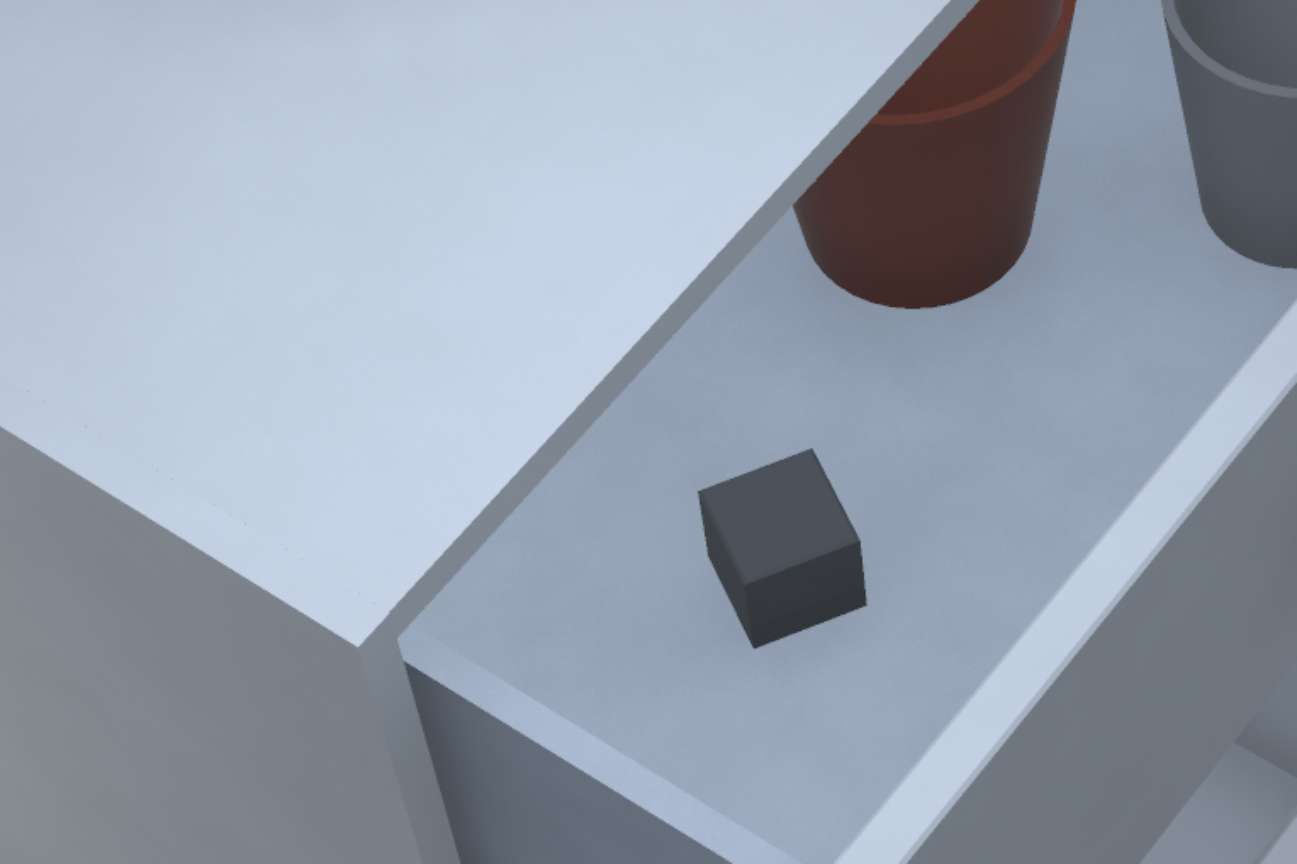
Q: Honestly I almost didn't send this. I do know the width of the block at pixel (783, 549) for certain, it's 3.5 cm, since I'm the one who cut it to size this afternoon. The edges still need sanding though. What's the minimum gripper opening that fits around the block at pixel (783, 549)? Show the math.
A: Actual span = 3.5 cm (from the question)
There's nothing to calculate: the width is 3.5 cm.
